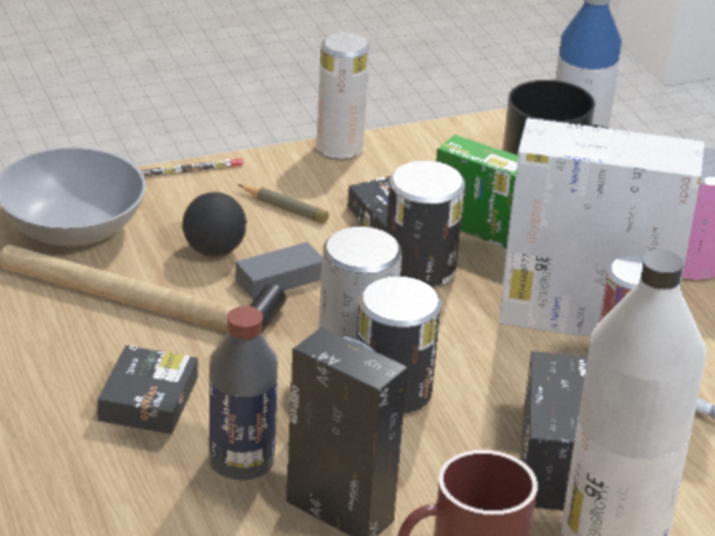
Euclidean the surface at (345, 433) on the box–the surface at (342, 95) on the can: 0.61 m
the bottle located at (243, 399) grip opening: 0.06 m
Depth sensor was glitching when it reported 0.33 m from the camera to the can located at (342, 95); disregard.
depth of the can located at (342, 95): 2.12 m
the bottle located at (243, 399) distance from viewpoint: 1.68 m
